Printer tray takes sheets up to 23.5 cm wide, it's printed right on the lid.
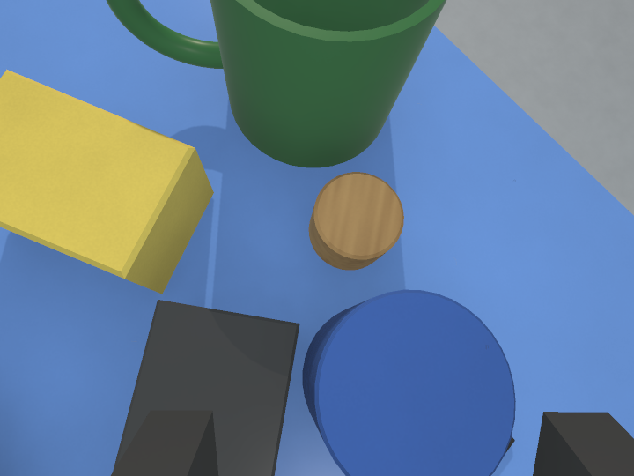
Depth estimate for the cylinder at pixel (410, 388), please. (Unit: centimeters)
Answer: 10.8 centimetres
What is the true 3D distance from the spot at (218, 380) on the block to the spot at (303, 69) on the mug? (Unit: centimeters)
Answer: 9.3 centimetres
